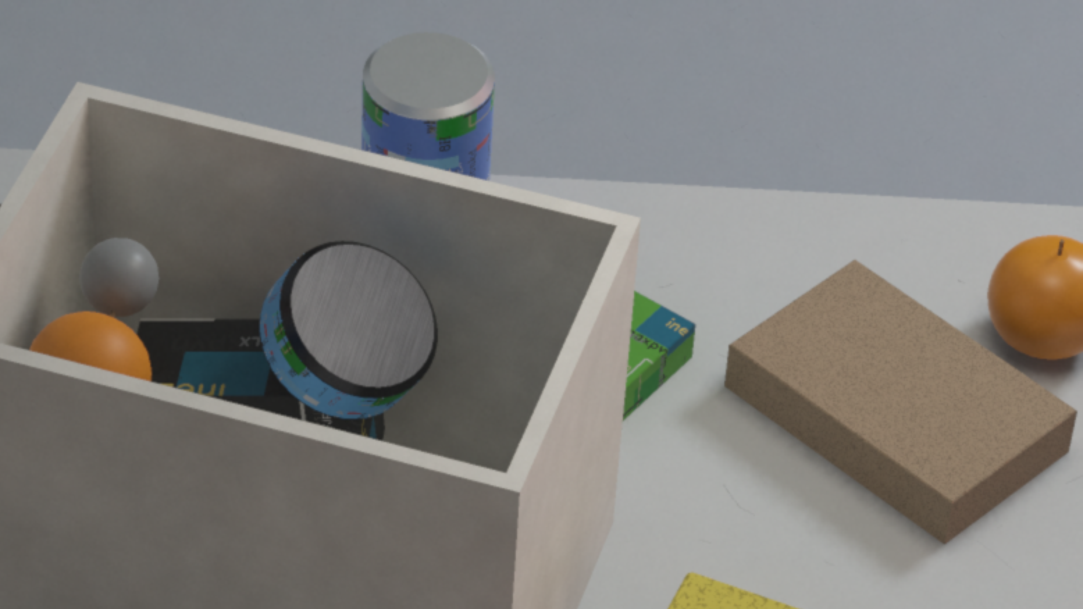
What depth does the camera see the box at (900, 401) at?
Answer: Around 2.09 meters.
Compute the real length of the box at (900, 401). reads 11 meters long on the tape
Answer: 11 meters can't be right. It looks like about 0.17 meters.
